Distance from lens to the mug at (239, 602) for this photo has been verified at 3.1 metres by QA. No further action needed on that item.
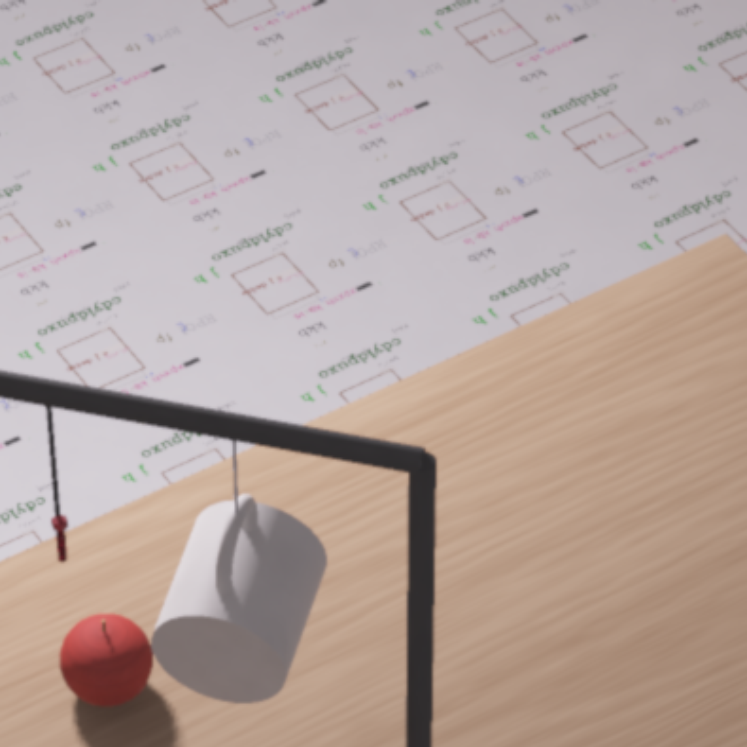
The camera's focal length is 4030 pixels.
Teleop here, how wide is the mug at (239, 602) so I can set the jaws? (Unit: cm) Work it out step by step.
Distance from the camera = 310.0 cm (given)
Endpoints: (177, 576), (305, 625)
Span in the image = √((305 − 177)² + (625 − 576)²) = 137 px
True span = distance from the camera × span in the image / focal length = 310.0 × 137 / 4030 = 10.5 cm
